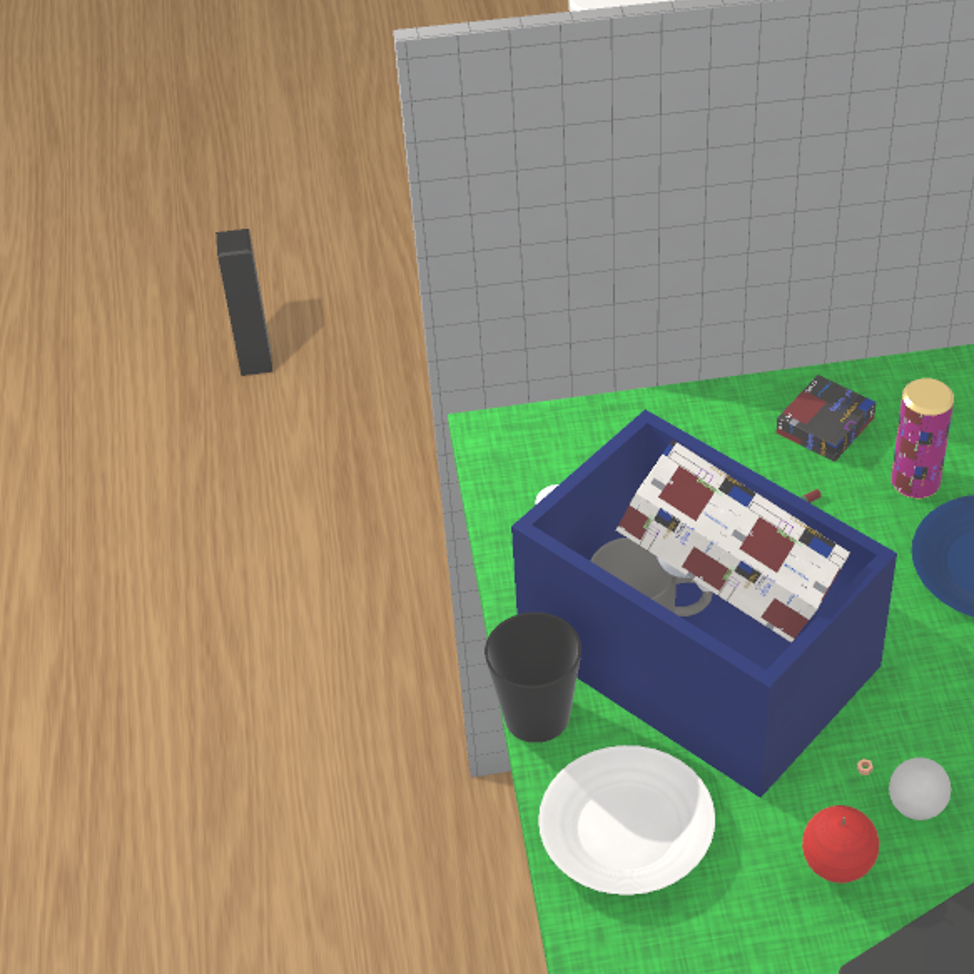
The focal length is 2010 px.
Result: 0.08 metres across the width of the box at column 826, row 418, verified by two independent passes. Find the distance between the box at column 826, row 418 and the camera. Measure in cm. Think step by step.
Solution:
Physical size ≈ 8.0 cm (your figure)
Endpoints: (793, 401), (859, 434)
Size in the image = sqrt((859 - 793)^2 + (434 - 401)^2) = 74 px
Depth = focal length * physical size / size in the image = 2010 * 8.0 / 74 = 217.3 cm
